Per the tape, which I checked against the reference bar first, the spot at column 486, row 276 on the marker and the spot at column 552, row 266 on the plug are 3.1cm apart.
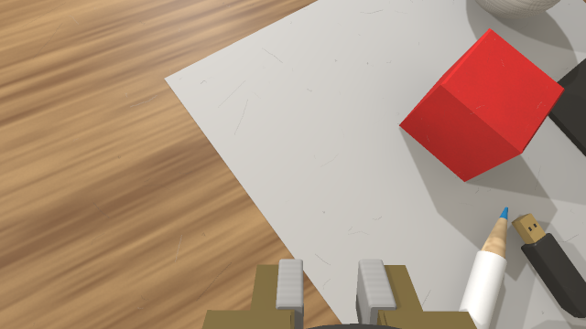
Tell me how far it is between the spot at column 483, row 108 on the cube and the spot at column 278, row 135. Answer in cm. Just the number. 7.7
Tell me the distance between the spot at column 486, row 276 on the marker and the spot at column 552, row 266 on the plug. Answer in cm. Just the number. 3.1
